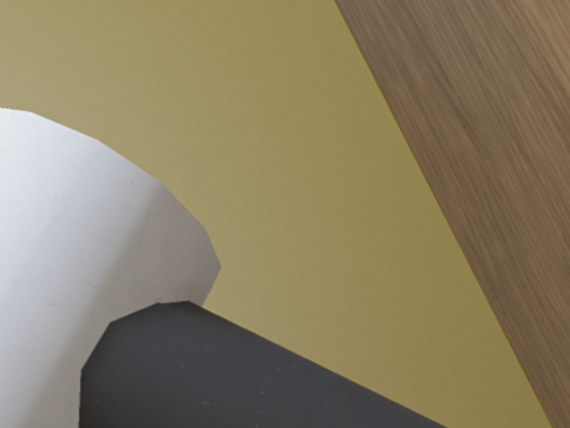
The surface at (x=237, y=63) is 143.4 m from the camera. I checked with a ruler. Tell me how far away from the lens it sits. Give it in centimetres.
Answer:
I think there's been a mix-up: it looks like 143.4 centimeters, not 143.4 m.
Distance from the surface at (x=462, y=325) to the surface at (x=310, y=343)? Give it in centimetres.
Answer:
Looks like 9.6 centimeters.
